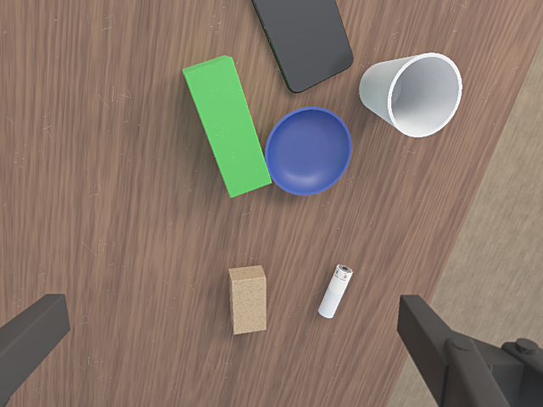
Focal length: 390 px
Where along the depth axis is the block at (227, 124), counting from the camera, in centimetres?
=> 35.4 cm
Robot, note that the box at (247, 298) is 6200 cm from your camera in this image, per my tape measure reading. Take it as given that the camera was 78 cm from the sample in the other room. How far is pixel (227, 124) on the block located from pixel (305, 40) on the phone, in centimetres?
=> 12.5 cm
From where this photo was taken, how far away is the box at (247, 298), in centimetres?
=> Roughly 46.9 cm. The 6200 cm figure must have the wrong number or unit.
